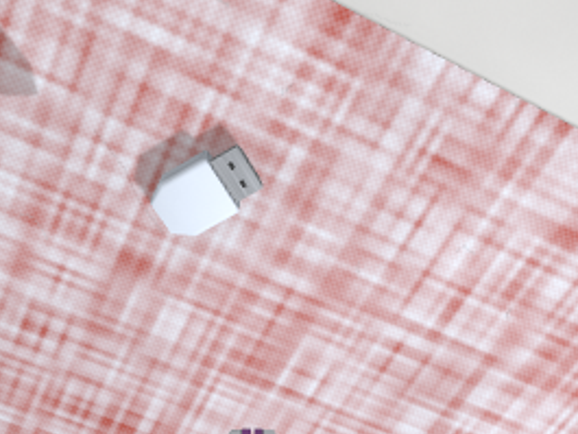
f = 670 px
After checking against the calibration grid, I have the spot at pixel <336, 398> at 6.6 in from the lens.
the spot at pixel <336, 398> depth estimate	6.6 in.
